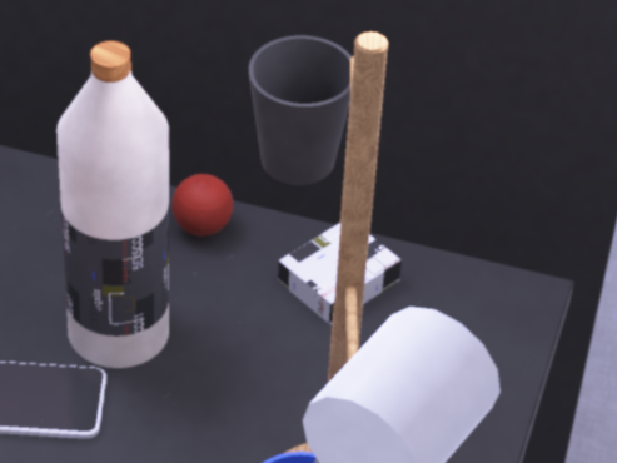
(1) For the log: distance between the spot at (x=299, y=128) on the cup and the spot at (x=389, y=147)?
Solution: Approximately 0.72 m.
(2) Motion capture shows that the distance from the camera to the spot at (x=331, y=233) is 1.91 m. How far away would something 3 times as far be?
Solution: 5.73 m.
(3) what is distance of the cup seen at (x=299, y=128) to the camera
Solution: Approximately 1.6 m.
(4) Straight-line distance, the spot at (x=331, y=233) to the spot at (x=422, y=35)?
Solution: Approximately 0.37 m.
